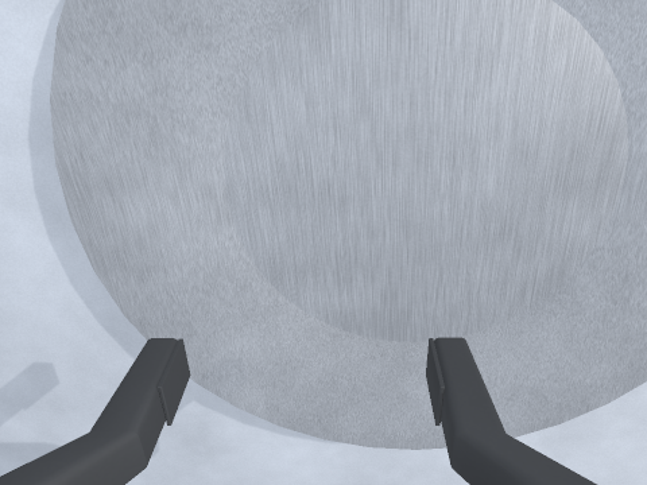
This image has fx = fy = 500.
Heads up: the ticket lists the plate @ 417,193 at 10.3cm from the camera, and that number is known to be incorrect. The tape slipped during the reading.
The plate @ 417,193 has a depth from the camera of 17cm.
